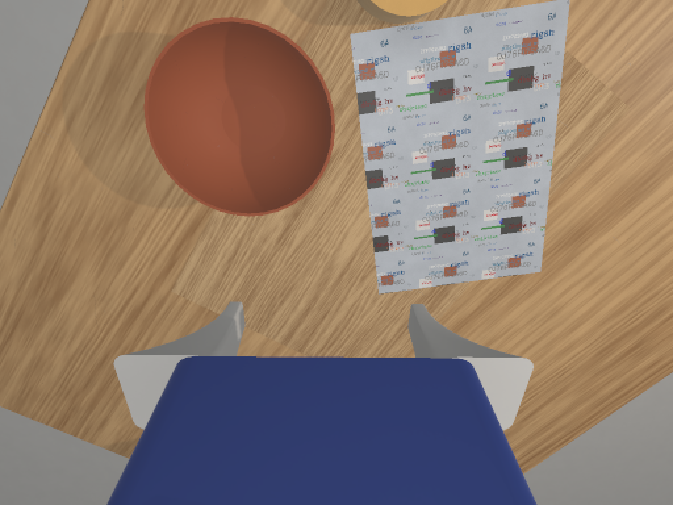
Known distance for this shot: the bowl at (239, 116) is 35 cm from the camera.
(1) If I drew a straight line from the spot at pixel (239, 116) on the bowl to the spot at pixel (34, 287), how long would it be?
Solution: 31.6 cm.
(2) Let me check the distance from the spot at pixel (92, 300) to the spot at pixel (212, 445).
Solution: 45.2 cm.
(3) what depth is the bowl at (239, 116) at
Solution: 35 cm.
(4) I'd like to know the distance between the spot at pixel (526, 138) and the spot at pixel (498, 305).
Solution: 20 cm.
